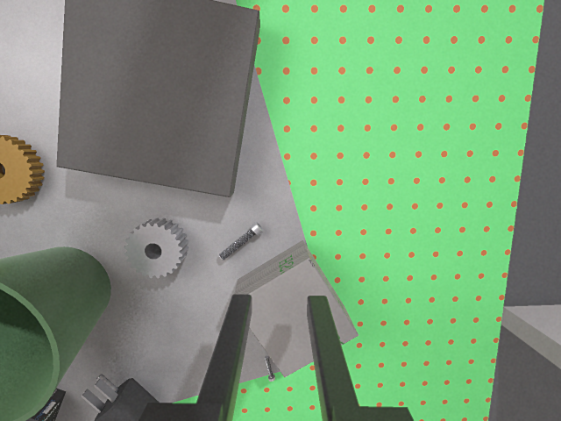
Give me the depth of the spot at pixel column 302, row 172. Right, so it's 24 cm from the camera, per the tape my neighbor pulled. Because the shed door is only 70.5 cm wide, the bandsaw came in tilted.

24 cm

